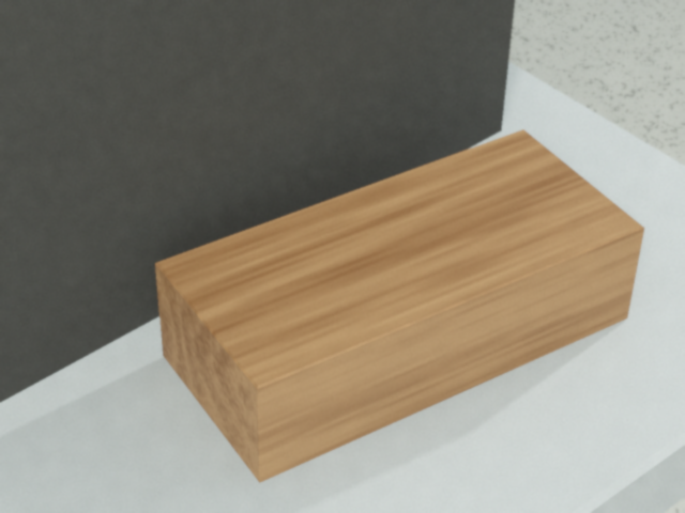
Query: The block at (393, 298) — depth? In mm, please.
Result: 384 millimeters
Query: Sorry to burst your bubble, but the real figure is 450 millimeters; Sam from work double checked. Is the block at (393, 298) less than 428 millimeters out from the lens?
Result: No
